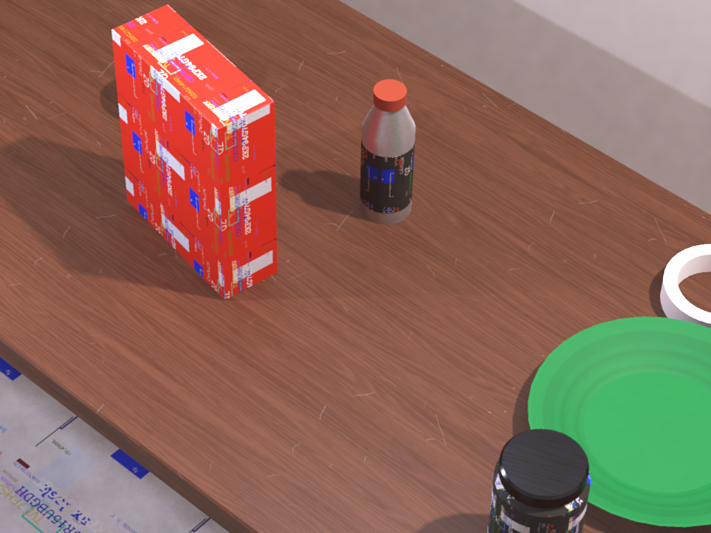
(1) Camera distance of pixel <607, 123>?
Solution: 233 cm.
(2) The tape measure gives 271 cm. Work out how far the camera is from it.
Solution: 271 cm.
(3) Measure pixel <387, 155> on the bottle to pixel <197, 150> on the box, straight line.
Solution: 23 cm.
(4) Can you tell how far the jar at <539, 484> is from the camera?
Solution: 175 cm.
